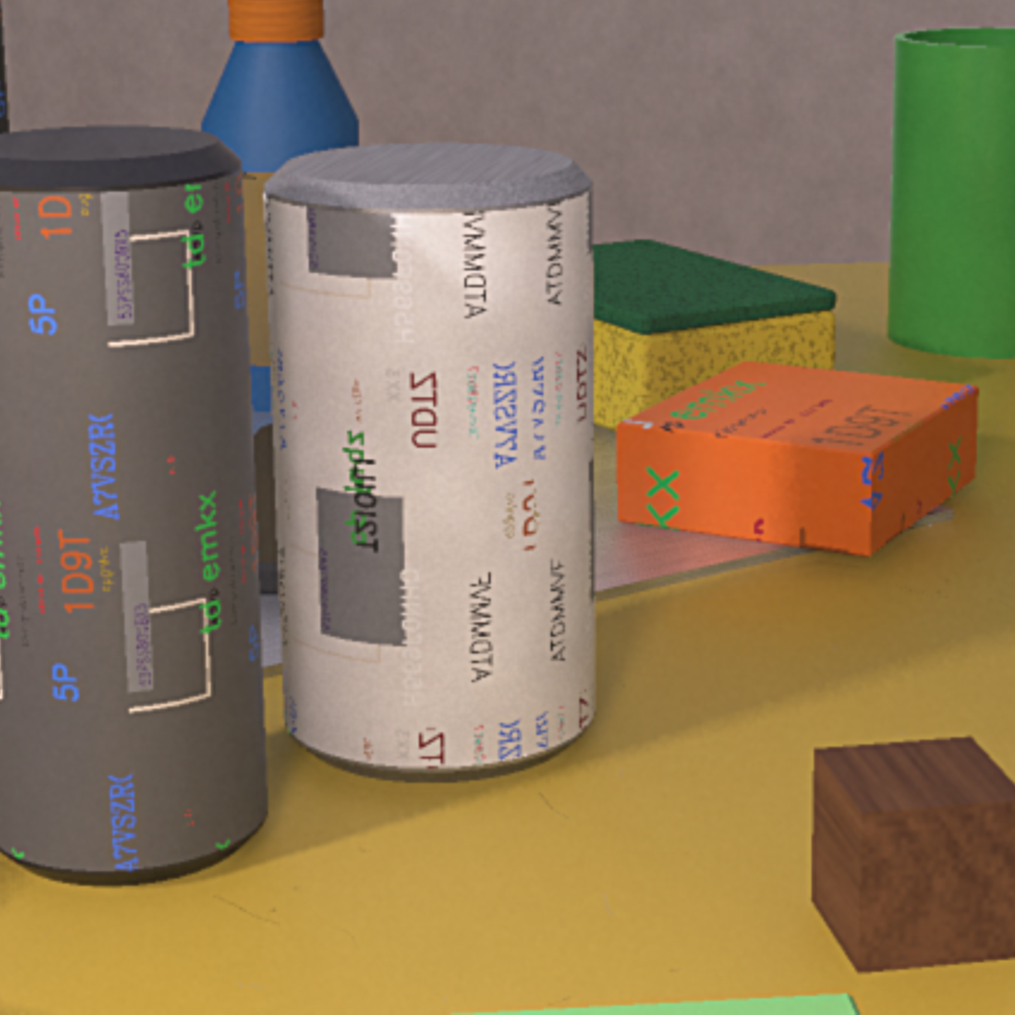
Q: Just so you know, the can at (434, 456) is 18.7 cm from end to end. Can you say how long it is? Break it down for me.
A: Actual span ≈ 18.7 cm (as stated)
So the length is 18.7 cm.
